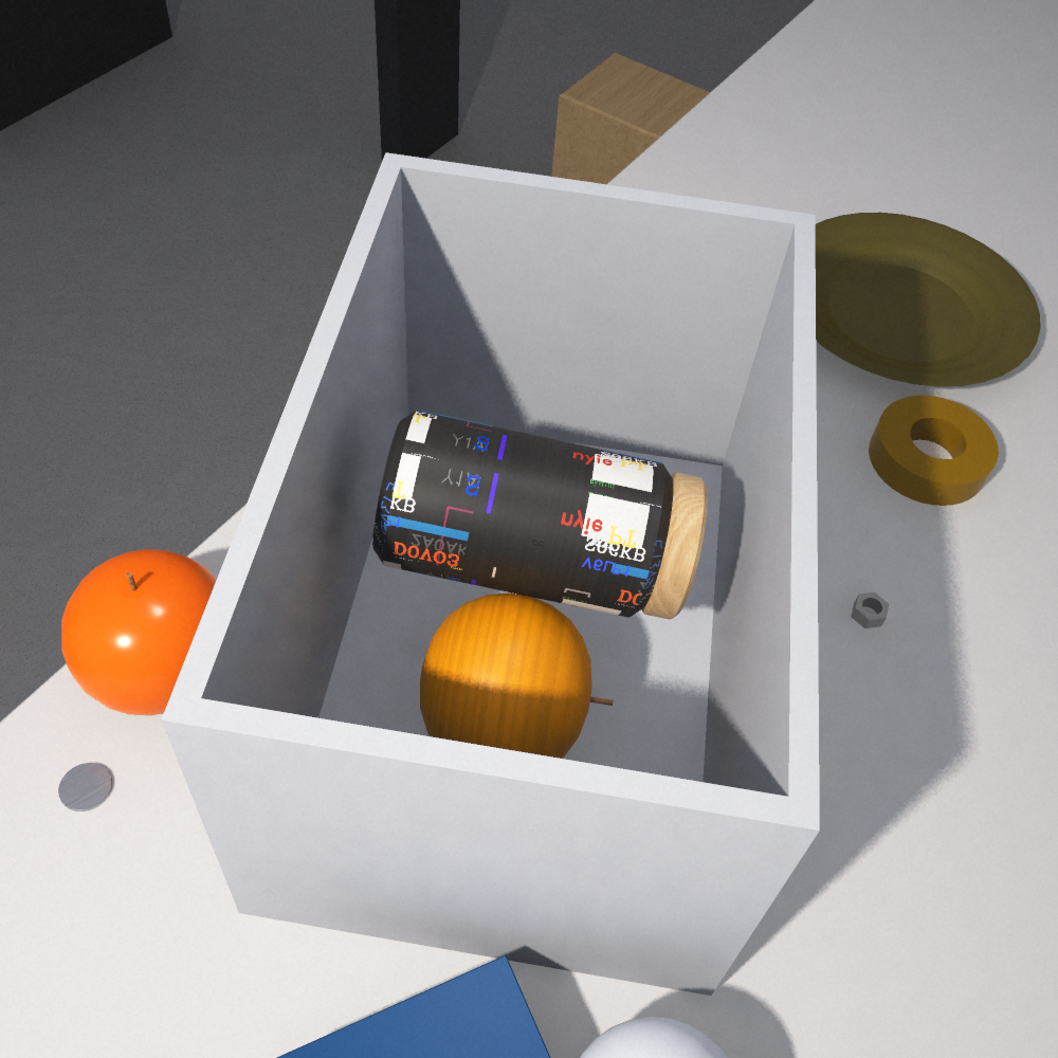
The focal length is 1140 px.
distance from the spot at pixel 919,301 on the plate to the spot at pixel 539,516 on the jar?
Approx. 0.401m.
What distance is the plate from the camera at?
Approx. 0.744m.
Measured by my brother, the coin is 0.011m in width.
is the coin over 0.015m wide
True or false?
False.
